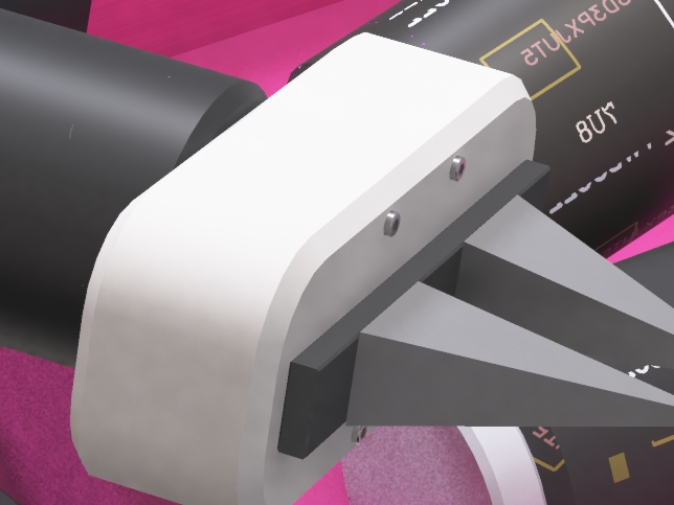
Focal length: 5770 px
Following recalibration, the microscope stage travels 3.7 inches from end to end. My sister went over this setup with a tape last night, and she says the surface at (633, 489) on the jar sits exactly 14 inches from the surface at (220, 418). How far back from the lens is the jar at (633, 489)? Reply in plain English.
Depth: 55.4 inches.
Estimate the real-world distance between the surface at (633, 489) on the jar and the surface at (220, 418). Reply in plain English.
The stated value is 14 inches.
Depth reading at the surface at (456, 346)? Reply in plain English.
42.8 inches from the camera.
